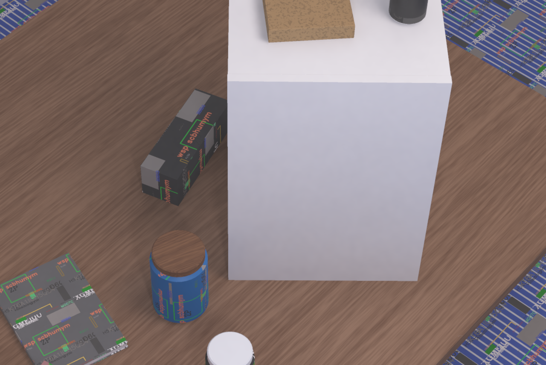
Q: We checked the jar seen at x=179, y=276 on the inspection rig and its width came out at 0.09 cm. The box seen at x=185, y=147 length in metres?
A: 0.21 m
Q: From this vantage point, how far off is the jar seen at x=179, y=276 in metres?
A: 2.02 m
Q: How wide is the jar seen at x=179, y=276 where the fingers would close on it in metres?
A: 0.09 cm can't be right. It looks like about 0.09 m.
